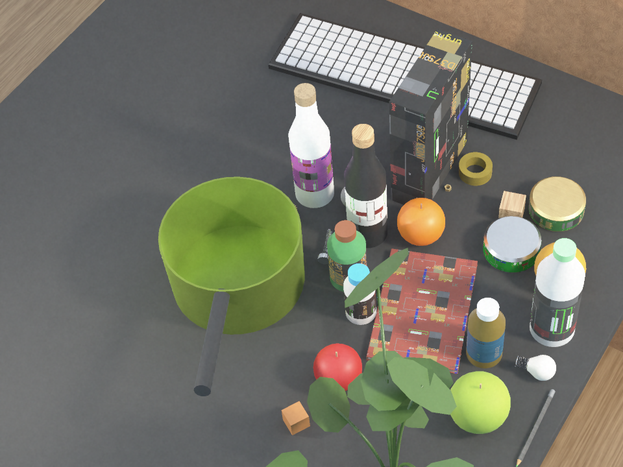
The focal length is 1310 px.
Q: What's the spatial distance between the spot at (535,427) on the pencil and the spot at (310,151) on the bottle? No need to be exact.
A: around 51cm
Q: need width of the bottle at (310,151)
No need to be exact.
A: around 6cm
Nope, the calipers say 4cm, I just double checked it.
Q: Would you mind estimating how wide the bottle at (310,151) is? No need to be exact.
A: 4cm
